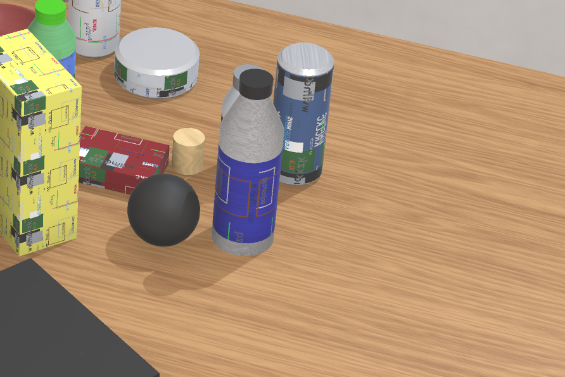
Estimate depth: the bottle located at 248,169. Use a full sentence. In camera coordinates, the bottle located at 248,169 has a depth of 2.08 m.
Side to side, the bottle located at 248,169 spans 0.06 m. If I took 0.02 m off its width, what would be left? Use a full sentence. That would be 0.04 m.
